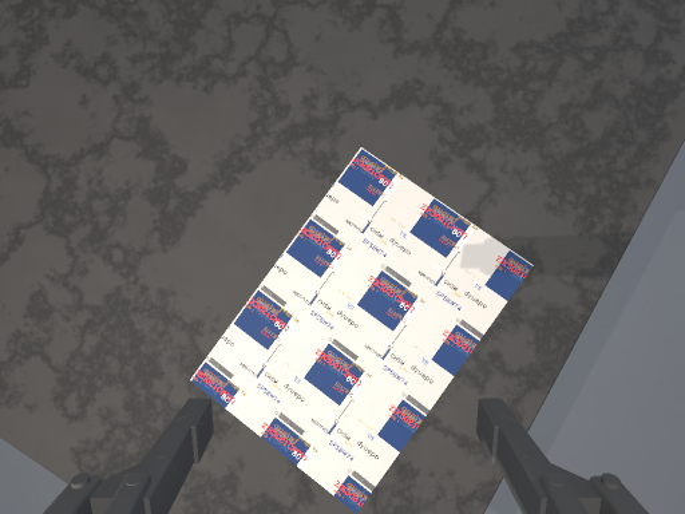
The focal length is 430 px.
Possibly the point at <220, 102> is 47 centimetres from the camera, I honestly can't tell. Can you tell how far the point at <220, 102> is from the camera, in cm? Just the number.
46.4
